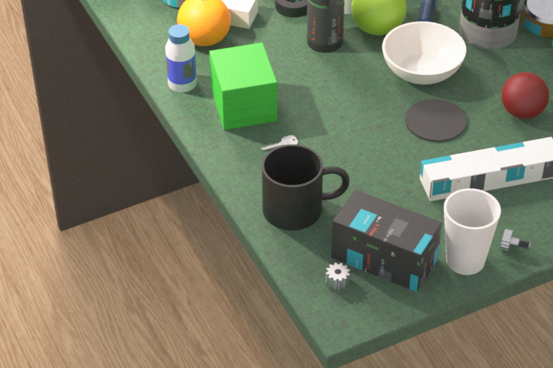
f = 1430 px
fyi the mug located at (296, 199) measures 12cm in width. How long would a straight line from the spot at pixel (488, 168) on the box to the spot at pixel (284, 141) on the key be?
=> 37cm
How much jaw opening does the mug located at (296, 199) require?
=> 12cm
